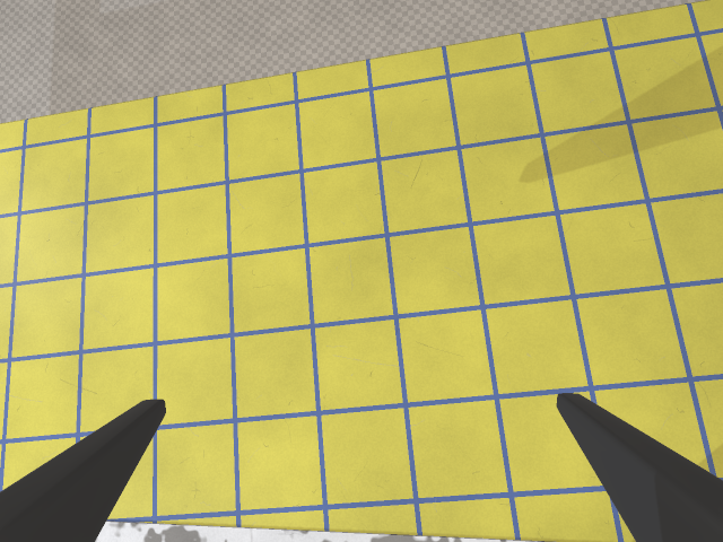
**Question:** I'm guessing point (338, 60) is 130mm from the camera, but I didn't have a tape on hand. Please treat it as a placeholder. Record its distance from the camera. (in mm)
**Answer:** About 1105mm

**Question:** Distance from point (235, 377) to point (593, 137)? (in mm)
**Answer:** About 187mm

